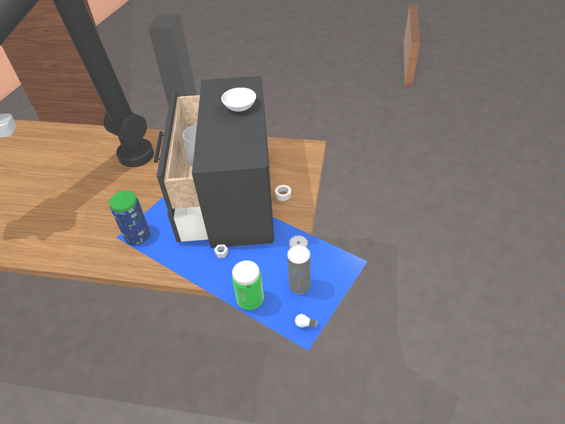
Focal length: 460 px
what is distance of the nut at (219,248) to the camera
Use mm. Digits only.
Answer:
1247
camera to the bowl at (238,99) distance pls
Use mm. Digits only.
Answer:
1247
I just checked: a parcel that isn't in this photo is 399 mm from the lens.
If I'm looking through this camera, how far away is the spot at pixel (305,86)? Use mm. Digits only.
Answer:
3225
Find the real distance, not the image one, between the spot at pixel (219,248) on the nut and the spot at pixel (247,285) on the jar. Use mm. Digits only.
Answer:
231
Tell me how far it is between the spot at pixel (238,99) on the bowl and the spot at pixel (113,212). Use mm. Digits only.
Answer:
444
